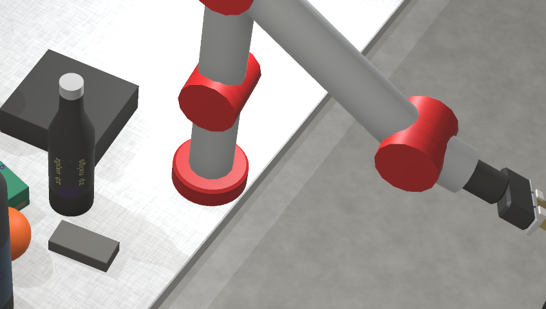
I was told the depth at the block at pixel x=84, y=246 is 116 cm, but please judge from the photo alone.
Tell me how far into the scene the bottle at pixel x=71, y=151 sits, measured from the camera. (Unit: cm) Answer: Estimated at 175 cm.
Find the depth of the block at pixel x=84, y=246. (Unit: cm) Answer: It's about 179 cm away.
